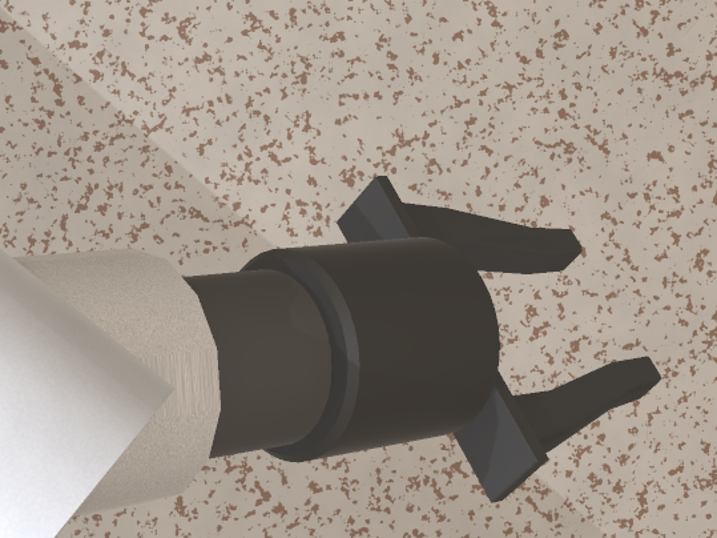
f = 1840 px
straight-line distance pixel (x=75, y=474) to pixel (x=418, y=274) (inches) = 6.1
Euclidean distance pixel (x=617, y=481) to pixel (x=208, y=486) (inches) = 13.6
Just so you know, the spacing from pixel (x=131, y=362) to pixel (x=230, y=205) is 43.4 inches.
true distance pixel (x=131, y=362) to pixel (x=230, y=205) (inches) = 43.4
